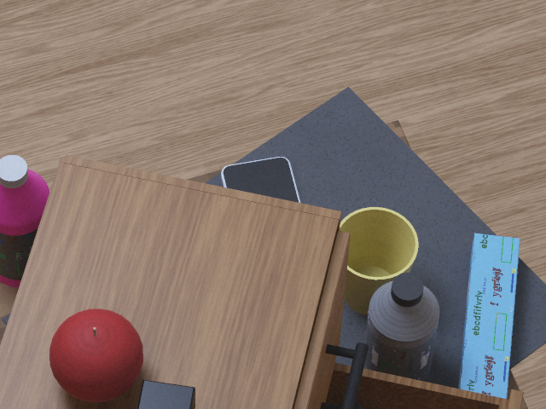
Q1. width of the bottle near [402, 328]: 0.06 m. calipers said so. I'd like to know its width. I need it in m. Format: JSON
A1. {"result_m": 0.06}

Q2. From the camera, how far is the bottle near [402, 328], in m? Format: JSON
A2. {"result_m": 2.18}

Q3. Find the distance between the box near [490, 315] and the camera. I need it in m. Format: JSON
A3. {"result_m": 2.28}

